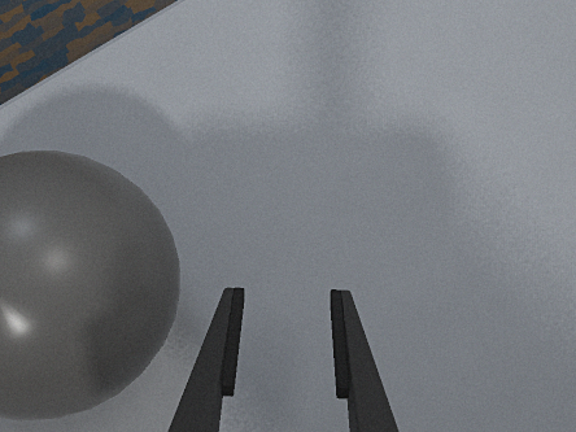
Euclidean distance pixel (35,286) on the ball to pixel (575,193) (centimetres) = 16.5
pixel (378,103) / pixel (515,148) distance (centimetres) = 4.7
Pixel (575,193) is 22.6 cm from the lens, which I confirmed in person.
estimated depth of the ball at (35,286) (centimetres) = 14.3
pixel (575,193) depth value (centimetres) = 22.6
